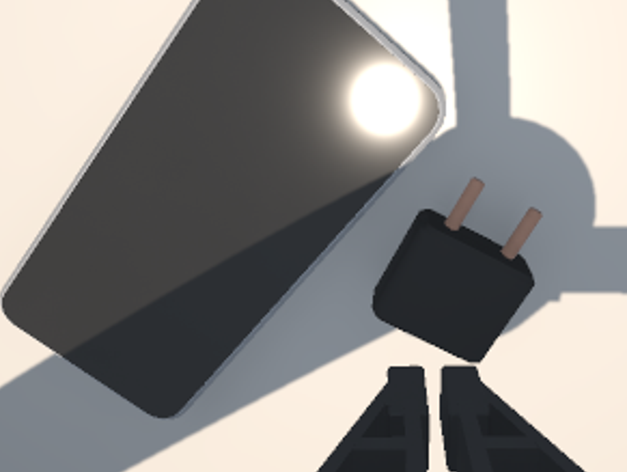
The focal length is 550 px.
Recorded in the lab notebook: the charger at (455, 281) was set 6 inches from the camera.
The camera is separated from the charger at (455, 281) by 6 inches.
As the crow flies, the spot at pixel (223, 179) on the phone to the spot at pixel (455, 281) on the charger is 2.9 inches.
